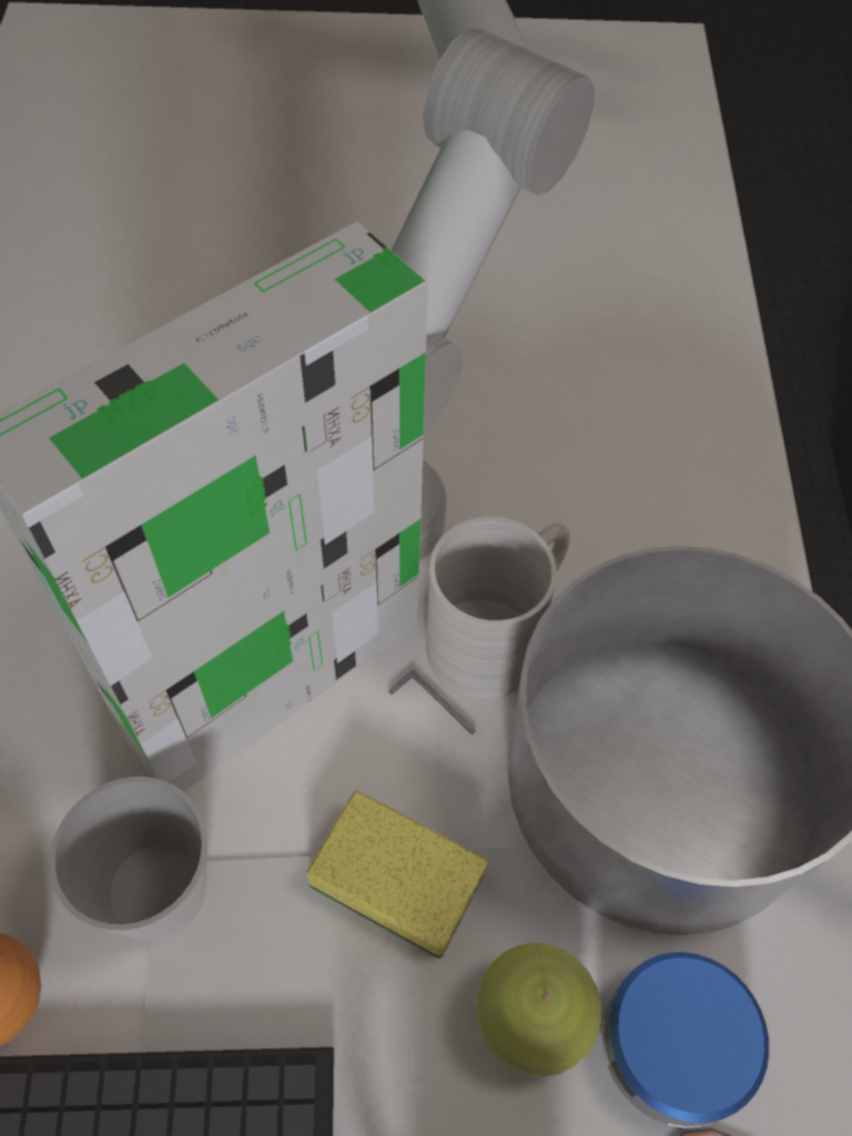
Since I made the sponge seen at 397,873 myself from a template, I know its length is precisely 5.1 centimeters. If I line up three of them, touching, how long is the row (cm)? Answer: 15.3
